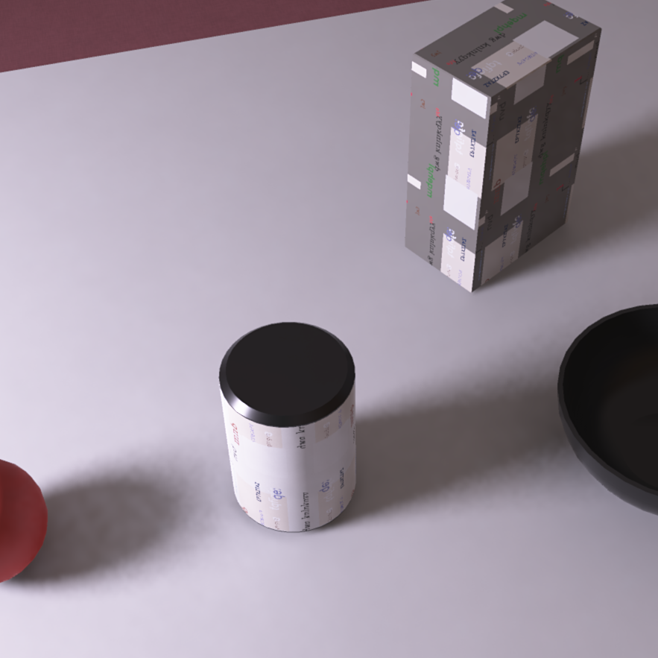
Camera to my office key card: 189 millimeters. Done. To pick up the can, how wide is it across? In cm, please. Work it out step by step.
Distance ≈ 64.0 cm
Endpoints: (226, 427), (355, 427)
Size in the image = 355 − 226 = 129 px
Focal length ≈ 1170 px
Physical size = distance × size in the image / focal length = 64.0 × 129 / 1170 = 7.1 cm
